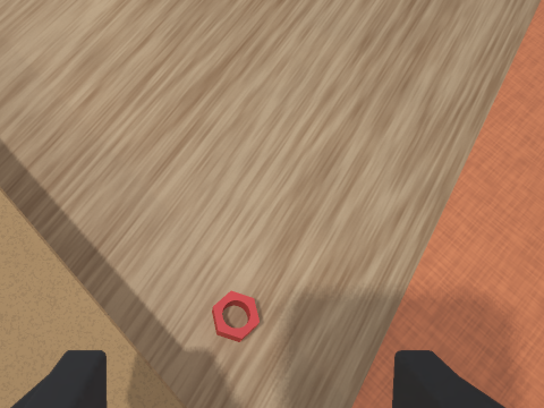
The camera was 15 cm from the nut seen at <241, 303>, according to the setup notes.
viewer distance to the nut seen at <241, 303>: 15 cm.
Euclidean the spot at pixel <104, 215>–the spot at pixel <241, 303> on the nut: 5 cm.
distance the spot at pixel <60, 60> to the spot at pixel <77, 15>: 2 cm.
